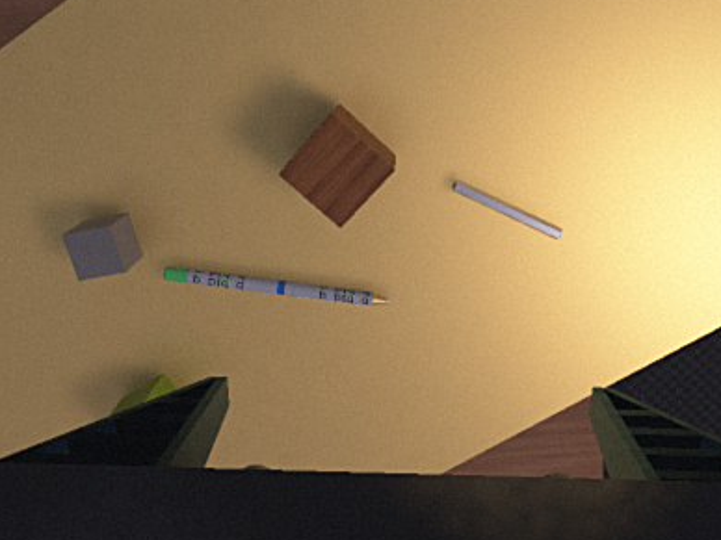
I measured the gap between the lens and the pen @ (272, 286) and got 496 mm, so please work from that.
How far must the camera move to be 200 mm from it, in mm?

296 mm.

